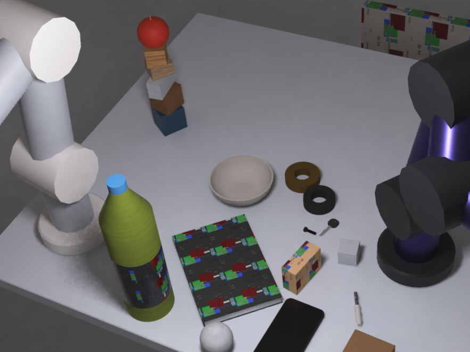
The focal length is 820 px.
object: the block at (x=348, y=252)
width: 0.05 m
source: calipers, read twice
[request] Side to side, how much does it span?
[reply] 0.05 m
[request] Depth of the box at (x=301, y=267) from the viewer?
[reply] 1.9 m
